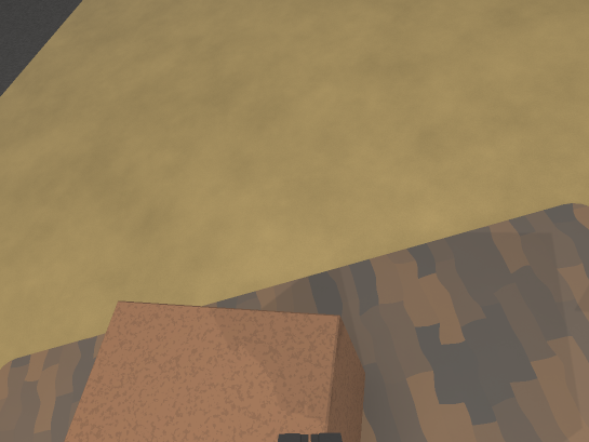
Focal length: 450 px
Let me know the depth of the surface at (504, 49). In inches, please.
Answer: 14.5
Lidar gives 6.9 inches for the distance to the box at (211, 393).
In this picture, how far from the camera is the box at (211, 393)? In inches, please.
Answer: 6.9
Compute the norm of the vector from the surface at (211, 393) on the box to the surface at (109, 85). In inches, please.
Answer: 16.1
